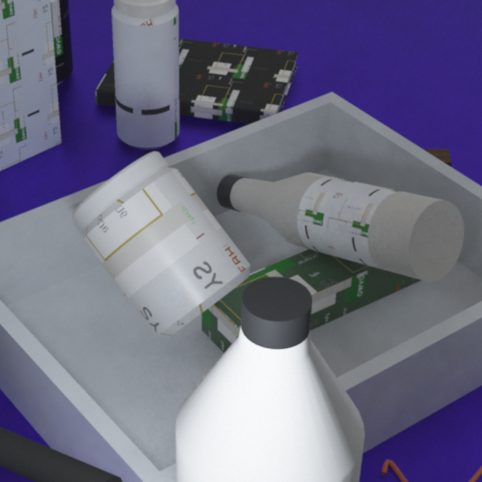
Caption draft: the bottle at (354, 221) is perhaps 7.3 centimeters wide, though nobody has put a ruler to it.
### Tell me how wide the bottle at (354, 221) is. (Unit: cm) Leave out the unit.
5.9

